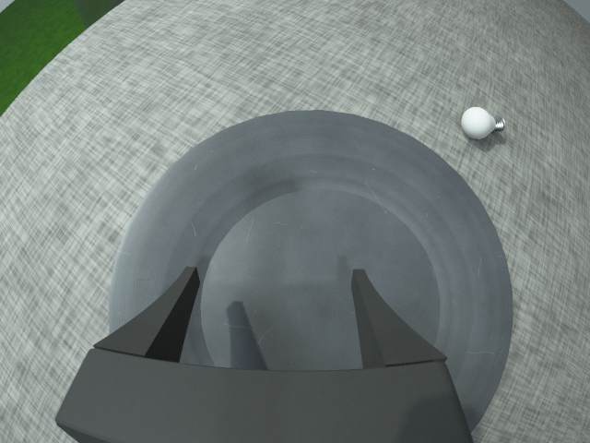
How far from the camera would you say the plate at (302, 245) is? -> 181 mm.
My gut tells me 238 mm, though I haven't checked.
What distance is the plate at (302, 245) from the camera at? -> 181 mm.
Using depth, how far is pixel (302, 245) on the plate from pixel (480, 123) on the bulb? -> 172 mm.
